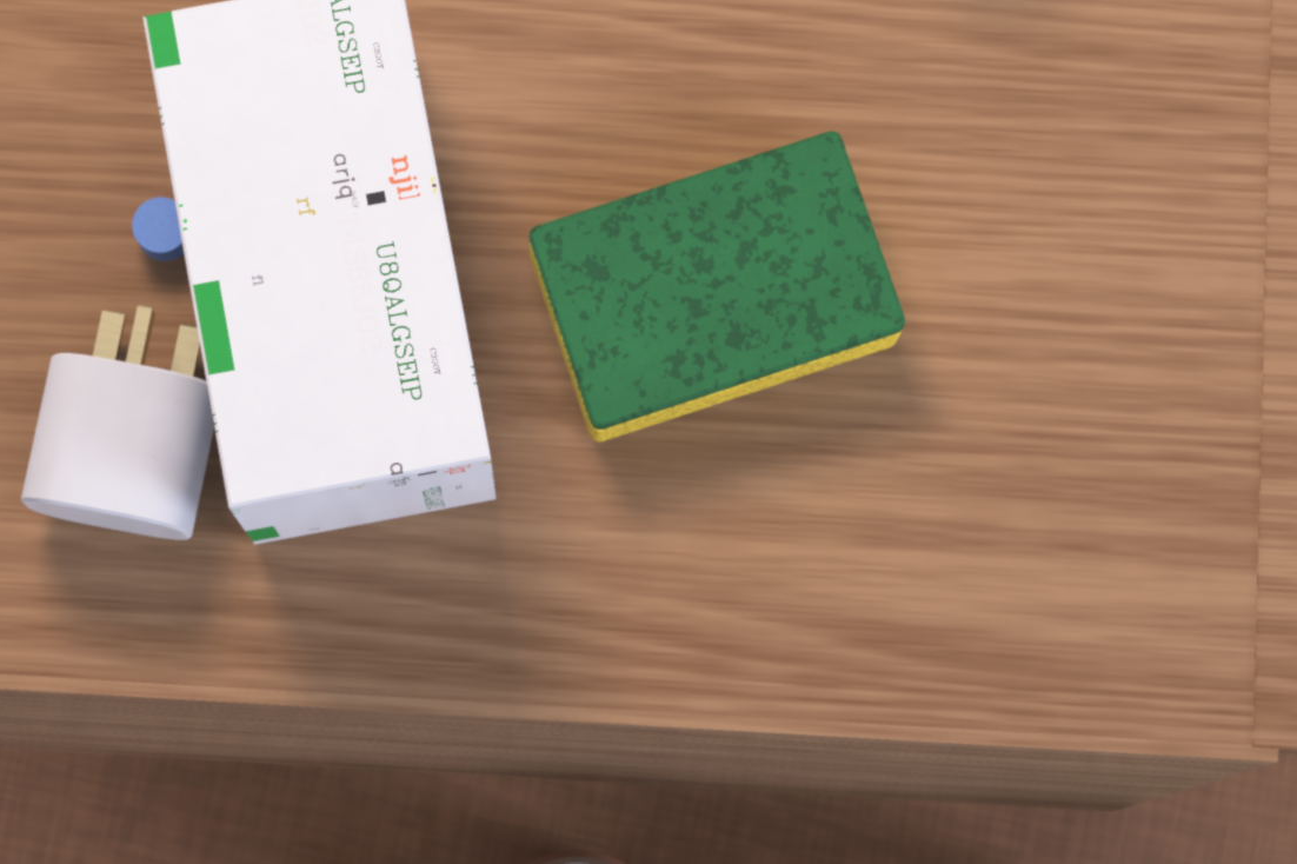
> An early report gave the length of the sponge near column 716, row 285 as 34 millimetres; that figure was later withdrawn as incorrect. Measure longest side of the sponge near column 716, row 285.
91 millimetres.
